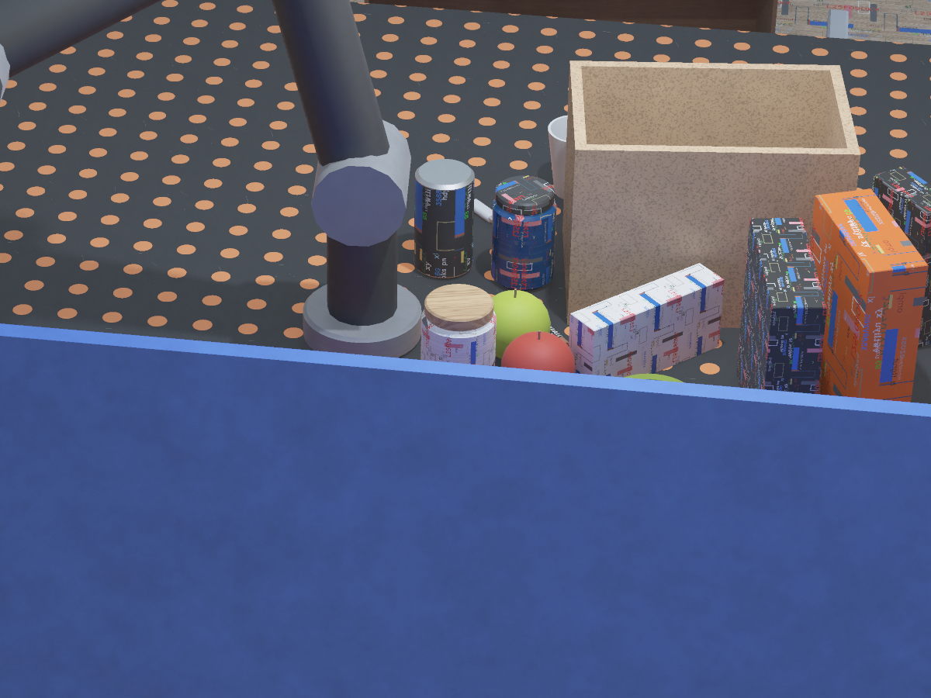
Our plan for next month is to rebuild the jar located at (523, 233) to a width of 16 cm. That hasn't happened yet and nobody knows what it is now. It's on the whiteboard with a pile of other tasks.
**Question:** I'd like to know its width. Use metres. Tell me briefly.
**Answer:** 0.07 m, roughly.

